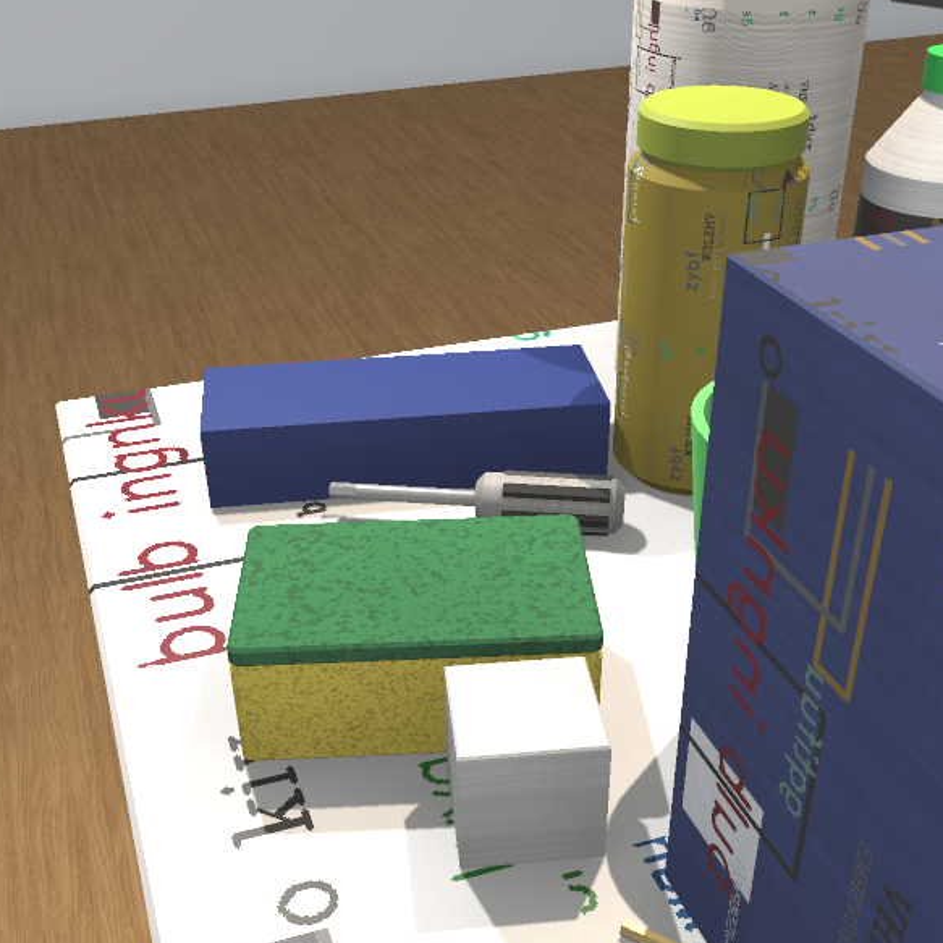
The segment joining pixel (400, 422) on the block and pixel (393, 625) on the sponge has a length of 0.14m.
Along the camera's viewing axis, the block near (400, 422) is 0.47m out.
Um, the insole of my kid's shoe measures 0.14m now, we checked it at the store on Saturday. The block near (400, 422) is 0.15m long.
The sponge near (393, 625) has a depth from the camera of 0.35m.
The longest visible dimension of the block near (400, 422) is 0.15m.
